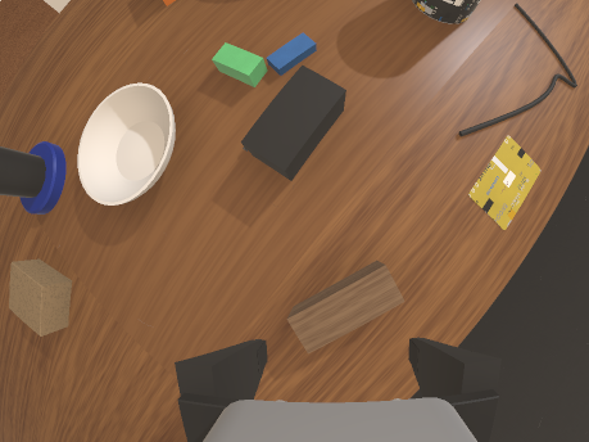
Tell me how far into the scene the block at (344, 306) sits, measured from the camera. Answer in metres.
0.216 meters
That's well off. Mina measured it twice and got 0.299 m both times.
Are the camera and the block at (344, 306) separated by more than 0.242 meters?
yep
